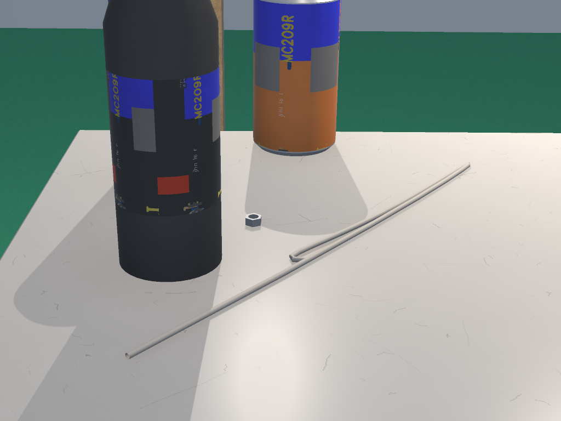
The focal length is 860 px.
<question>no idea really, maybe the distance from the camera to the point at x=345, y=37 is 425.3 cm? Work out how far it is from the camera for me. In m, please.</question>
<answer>Around 4.701 meters</answer>
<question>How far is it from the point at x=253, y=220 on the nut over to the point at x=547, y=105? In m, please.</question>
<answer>Around 3.259 meters</answer>
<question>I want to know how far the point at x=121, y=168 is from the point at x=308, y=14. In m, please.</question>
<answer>Around 0.224 meters</answer>
